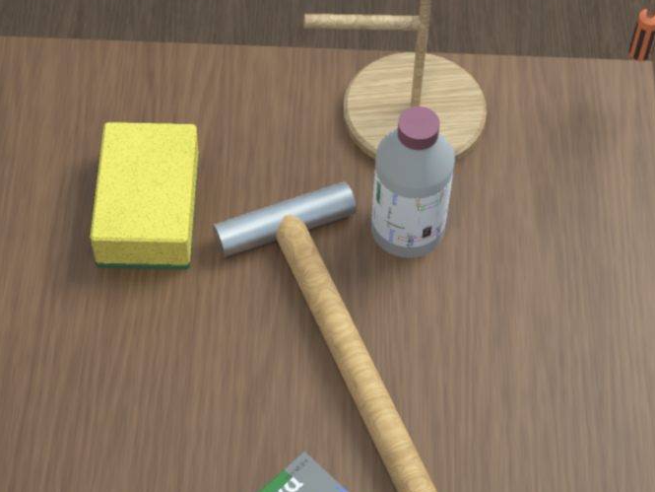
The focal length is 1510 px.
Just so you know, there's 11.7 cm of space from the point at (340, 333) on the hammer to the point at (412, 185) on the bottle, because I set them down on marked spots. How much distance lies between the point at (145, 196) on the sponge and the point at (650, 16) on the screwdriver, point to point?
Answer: I get 40.5 cm.
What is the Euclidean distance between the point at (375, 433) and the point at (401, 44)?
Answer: It comes to 145.4 cm.
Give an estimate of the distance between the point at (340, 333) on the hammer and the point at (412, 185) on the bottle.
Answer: 11.7 cm, going by the figure you gave.
